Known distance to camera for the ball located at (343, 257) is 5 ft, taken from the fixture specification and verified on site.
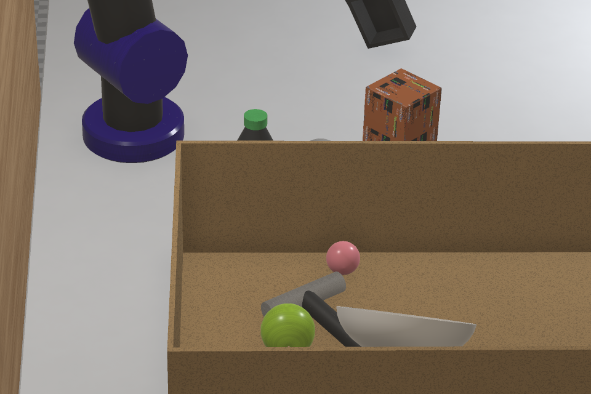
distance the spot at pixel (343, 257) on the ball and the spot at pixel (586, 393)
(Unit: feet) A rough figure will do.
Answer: It comes to 1 ft.
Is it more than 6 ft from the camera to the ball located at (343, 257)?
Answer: Nope.
